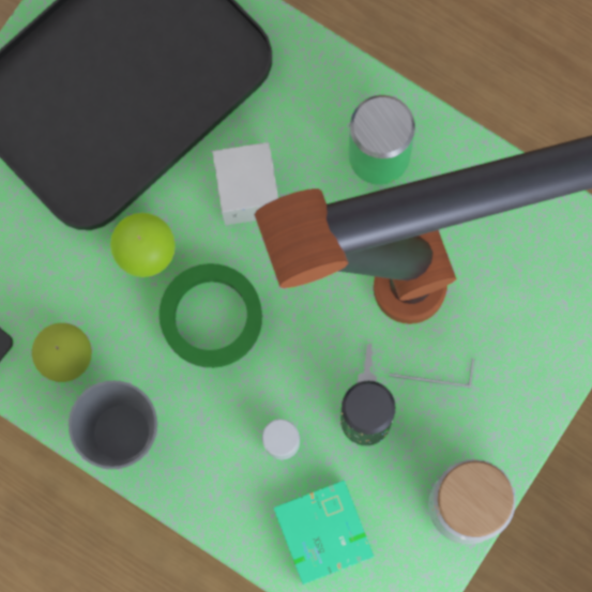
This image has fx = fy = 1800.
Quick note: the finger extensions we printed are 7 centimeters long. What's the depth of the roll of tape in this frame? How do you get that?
Real size ≈ 10.6 cm
Opposite edges: (165, 338), (256, 293)
Size in pixels = √((256 − 165)² + (338 − 293)²) = 102 px
Distance from the camera = focal length × real size / size in pixels = 1800 × 10.6 / 102 = 187.1 cm
